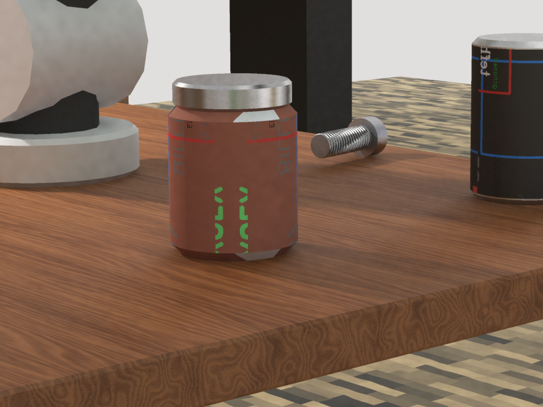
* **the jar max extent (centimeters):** 11.3
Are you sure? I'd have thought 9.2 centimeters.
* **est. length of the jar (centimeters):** 11.3
